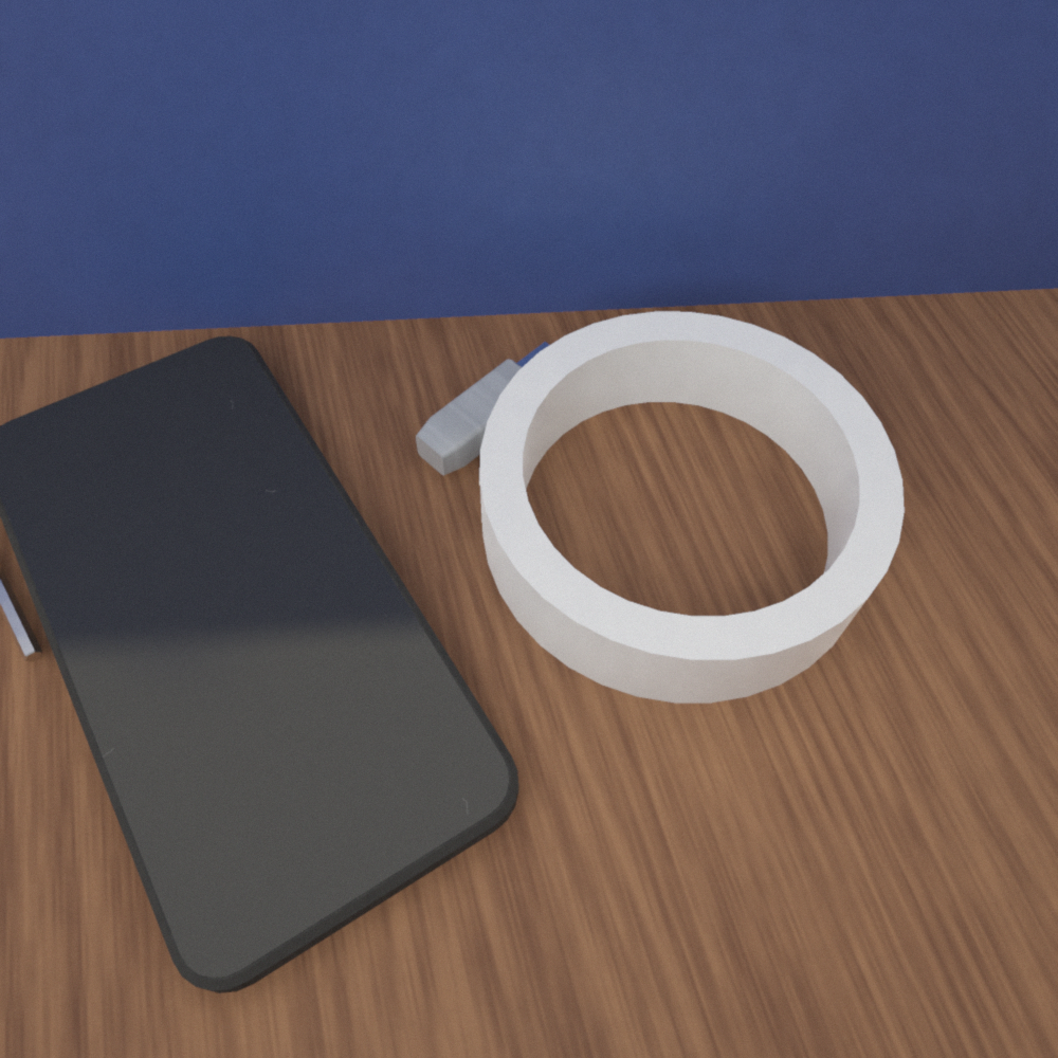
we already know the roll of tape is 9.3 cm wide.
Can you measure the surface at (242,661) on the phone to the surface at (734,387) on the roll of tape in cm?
around 13.8 cm

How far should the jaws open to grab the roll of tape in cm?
9.3 cm

